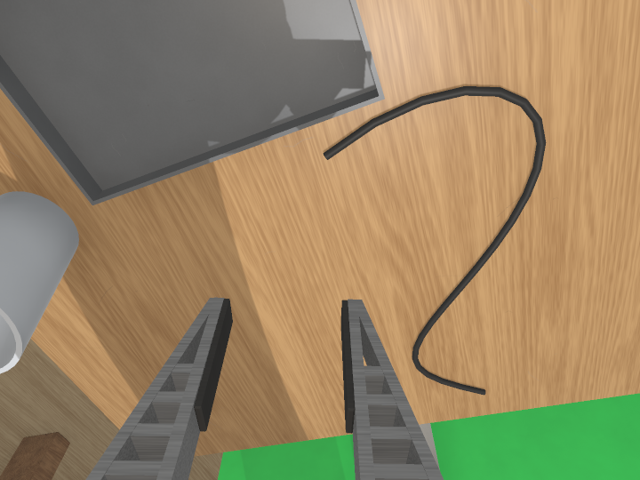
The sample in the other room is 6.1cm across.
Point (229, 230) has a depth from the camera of 27.5cm.
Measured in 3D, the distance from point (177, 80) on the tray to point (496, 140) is 17.1cm.
